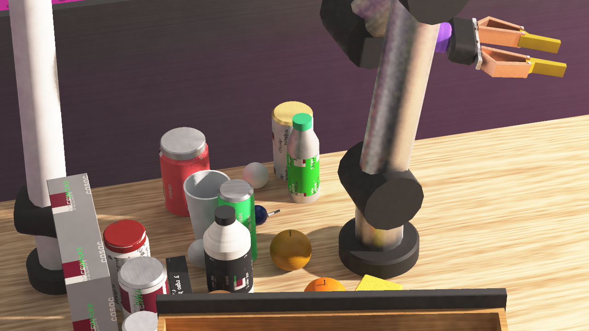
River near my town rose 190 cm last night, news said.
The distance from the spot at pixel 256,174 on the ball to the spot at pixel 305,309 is 55 cm.
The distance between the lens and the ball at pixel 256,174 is 203 cm.
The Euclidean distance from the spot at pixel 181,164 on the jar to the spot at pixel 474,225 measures 46 cm.
